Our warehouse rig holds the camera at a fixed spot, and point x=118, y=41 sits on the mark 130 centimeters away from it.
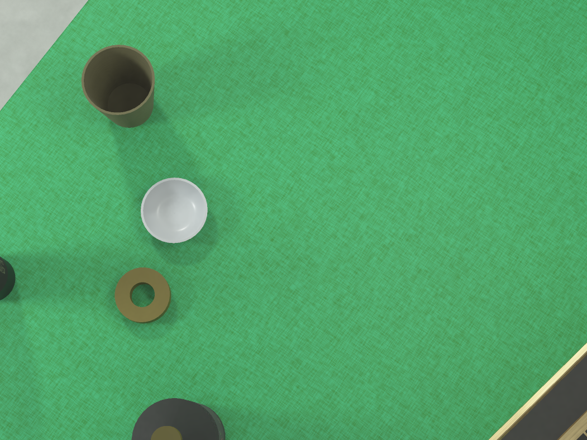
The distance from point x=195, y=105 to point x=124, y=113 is 12.5 centimeters.
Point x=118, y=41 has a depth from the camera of 130 centimeters.
